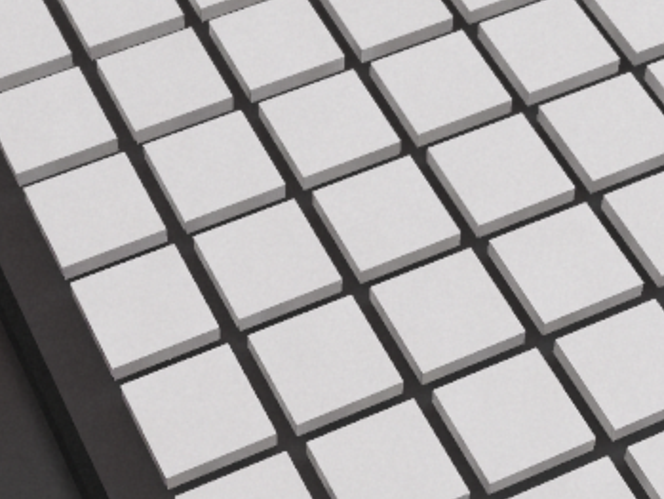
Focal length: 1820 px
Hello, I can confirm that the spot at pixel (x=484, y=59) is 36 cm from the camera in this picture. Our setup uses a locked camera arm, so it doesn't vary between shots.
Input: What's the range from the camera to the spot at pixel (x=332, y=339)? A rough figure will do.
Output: 32 cm
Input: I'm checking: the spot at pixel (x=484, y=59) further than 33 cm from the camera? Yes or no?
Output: Yes
